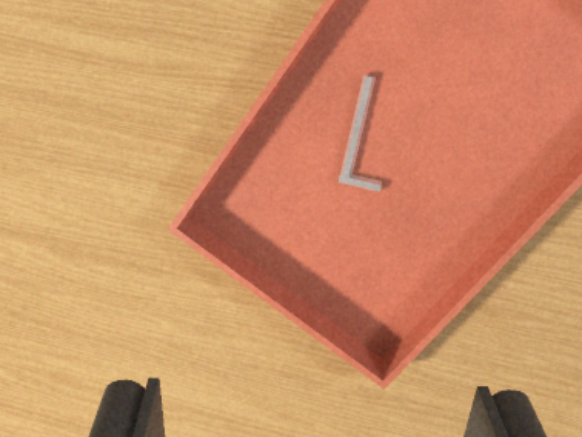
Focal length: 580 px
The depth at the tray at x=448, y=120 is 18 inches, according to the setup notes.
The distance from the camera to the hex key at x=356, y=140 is 18.3 inches.
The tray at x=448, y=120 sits 18 inches from the camera.
